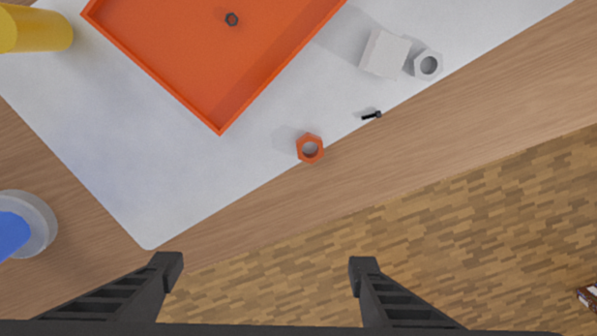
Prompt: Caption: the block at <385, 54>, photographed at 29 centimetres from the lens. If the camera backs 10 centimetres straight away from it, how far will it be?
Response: 39 centimetres.

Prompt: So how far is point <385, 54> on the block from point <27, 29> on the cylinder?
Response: Approx. 27.4 centimetres.

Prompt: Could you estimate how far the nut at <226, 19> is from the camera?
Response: Approx. 29.4 centimetres.

